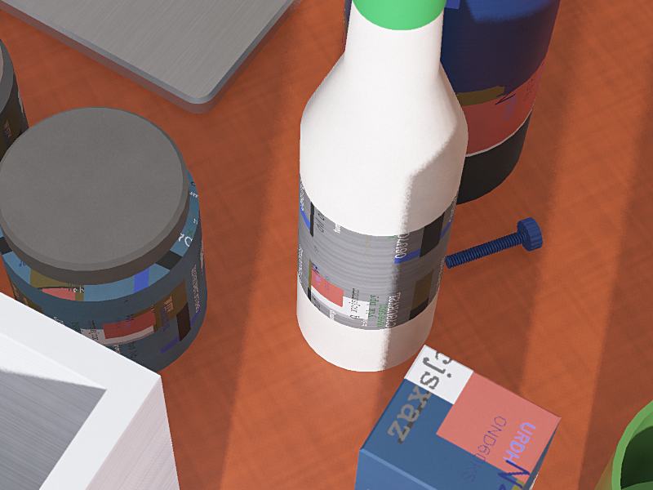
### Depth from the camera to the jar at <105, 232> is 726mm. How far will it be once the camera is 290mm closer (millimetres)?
436mm

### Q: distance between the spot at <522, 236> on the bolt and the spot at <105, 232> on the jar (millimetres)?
around 269mm

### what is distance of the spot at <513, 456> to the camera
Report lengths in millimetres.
around 552mm

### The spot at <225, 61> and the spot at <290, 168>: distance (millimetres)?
around 83mm

